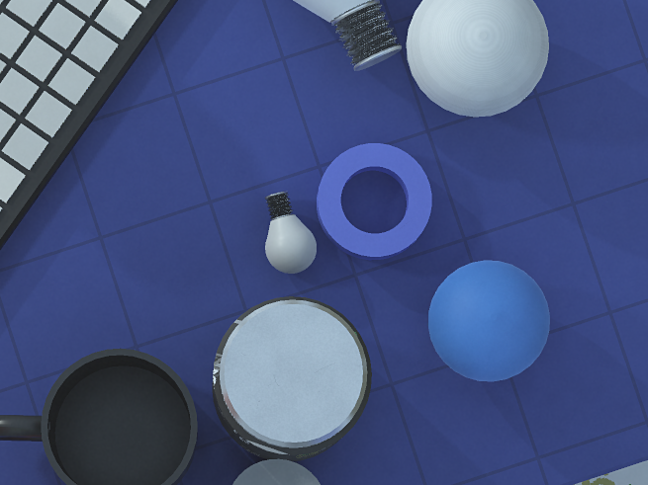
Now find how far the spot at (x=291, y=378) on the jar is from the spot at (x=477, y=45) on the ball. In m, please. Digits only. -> 0.19
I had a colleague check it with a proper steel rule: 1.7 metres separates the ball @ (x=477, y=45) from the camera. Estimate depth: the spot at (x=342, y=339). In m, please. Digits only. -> 1.62
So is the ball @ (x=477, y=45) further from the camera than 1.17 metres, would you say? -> yes
